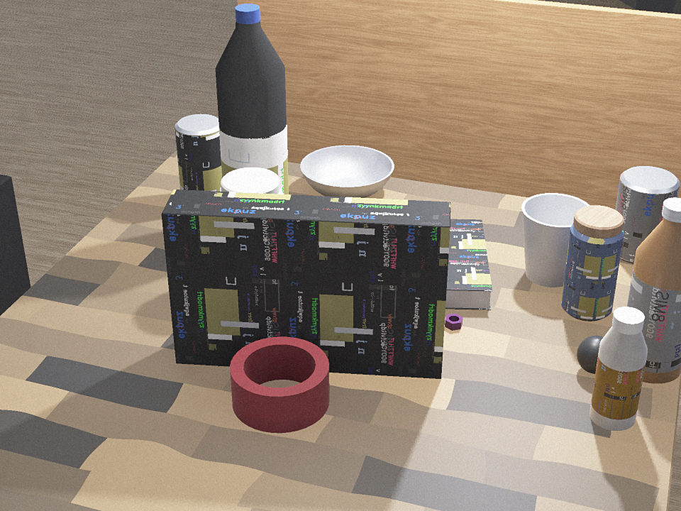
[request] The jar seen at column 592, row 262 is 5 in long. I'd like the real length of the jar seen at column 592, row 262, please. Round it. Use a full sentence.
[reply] Along its longest axis, the jar seen at column 592, row 262 measures 5 in.
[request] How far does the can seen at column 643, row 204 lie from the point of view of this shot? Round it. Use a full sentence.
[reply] The distance from the camera to the can seen at column 643, row 204 is 50 in.
